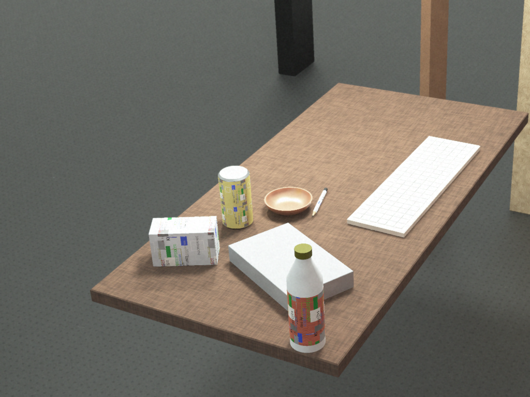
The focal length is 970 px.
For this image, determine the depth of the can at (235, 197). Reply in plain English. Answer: It's 2.02 meters away.
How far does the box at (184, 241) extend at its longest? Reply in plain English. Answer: It measures roughly 0.14 meters.
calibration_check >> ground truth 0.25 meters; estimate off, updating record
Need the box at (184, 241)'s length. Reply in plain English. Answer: It's 0.25 meters long.
